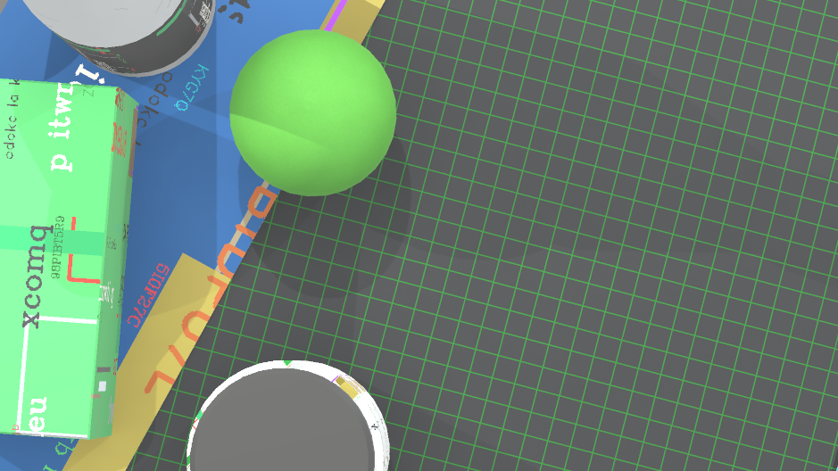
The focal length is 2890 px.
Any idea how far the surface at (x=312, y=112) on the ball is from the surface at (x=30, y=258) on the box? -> ~12.2 cm.
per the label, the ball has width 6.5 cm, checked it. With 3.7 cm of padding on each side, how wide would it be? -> 13.9 cm.
